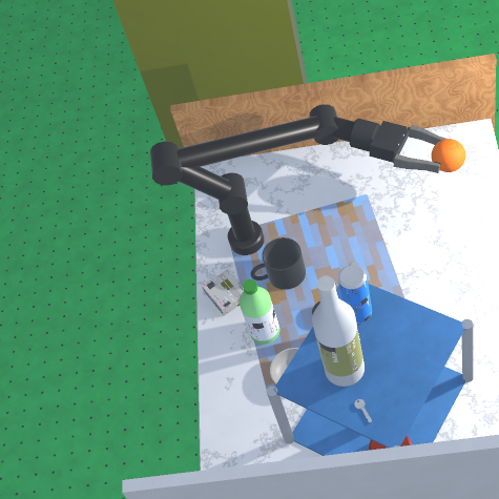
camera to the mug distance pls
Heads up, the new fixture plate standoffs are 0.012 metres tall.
2.35 metres

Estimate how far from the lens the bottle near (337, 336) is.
1.75 metres

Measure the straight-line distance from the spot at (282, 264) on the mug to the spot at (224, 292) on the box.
0.15 metres

